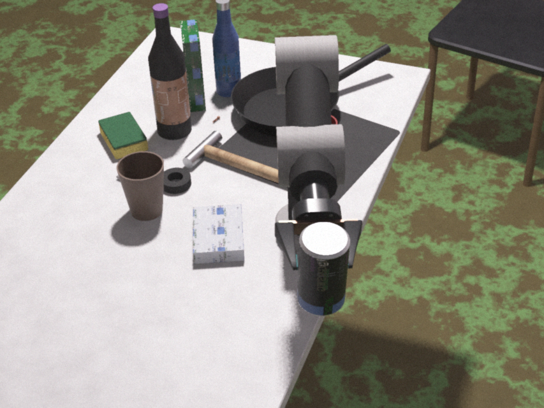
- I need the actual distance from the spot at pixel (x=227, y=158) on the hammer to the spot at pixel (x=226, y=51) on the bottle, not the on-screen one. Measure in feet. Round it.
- 1 foot
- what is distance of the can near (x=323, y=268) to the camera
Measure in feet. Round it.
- 4 feet
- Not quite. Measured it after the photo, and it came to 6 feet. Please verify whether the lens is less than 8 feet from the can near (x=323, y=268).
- Yep
